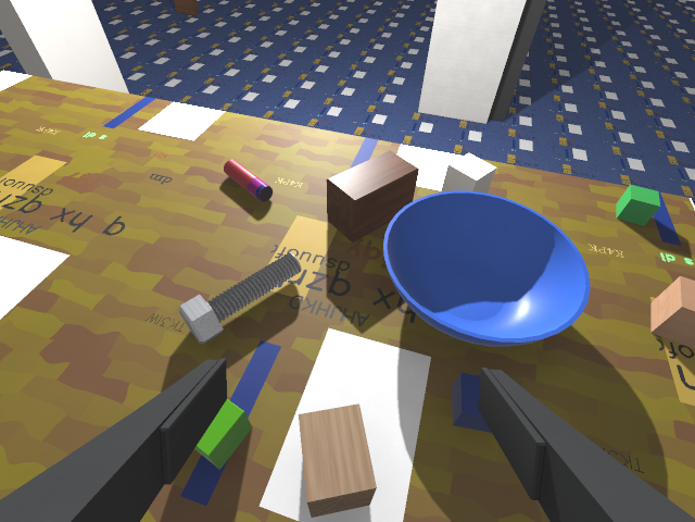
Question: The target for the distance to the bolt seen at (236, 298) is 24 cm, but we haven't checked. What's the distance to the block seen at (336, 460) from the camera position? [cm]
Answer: 19.2 centimetres

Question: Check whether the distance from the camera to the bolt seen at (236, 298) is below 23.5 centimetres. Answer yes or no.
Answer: No

